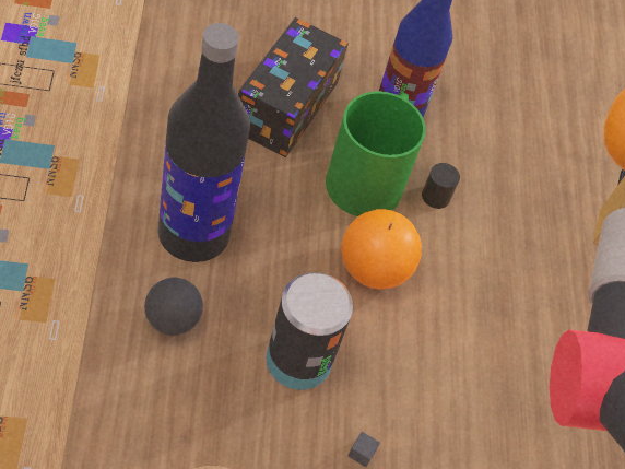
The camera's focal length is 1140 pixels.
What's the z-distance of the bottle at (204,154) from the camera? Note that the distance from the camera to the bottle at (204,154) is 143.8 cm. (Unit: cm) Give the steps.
Distance from the camera = 143.8 cm (your figure)
No estimate is needed, so the answer is 143.8 cm.
